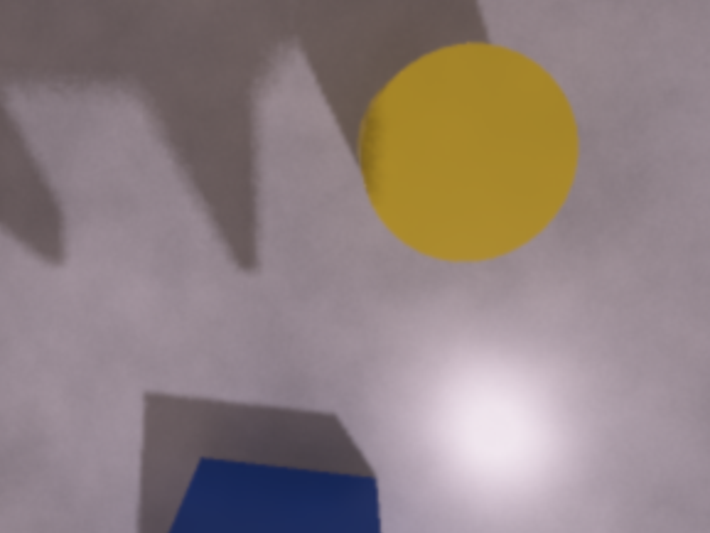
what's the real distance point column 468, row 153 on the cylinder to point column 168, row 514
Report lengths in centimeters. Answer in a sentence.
Taking depth into account, point column 468, row 153 on the cylinder and point column 168, row 514 are 14.4 centimeters apart.
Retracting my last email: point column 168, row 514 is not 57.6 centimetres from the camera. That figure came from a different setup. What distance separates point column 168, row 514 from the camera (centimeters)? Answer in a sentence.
Point column 168, row 514 has a depth from the camera of 24.5 centimeters.
